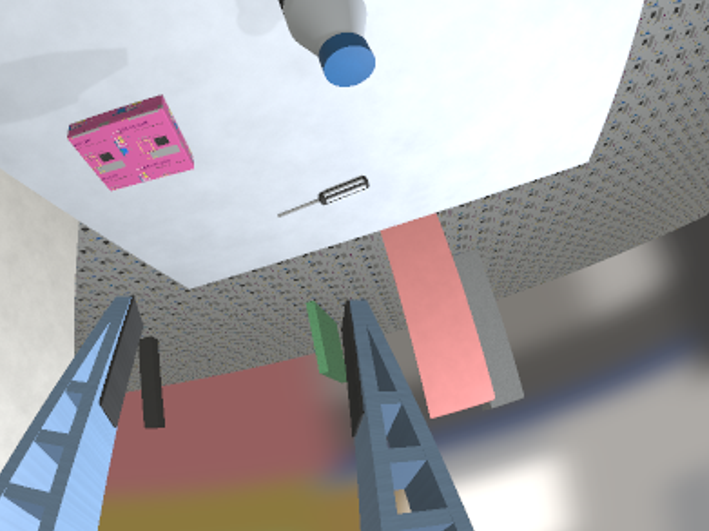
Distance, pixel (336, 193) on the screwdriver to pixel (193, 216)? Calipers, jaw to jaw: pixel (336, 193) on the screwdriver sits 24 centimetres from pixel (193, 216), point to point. 24 centimetres
